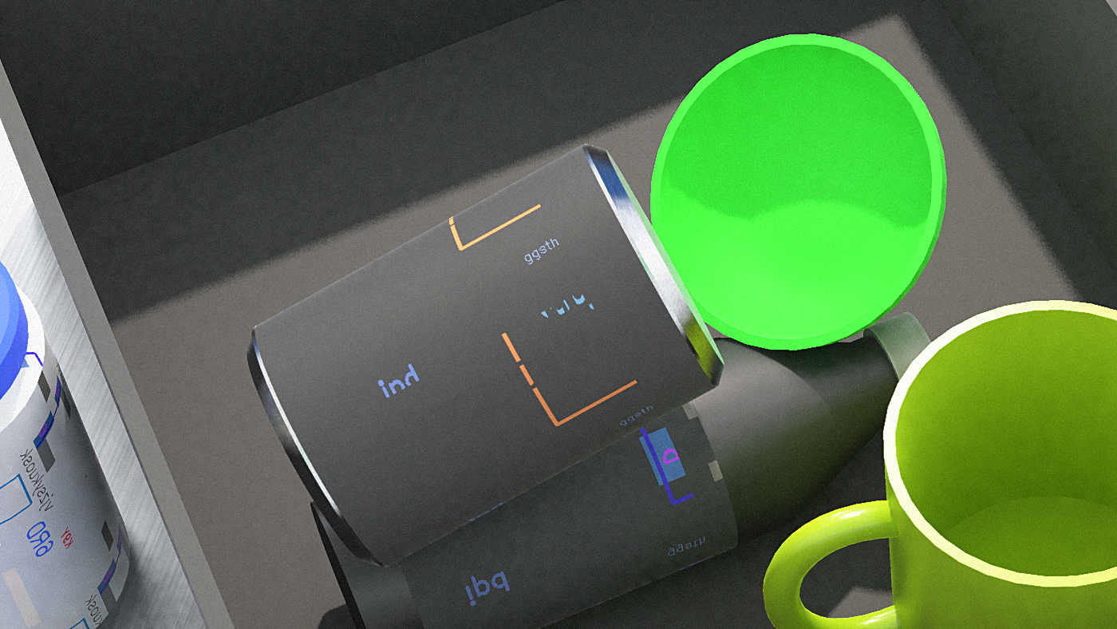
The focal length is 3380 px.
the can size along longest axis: 11.1 centimetres
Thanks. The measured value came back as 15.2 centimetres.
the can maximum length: 15.2 centimetres
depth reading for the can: 118.8 centimetres
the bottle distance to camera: 128.5 centimetres
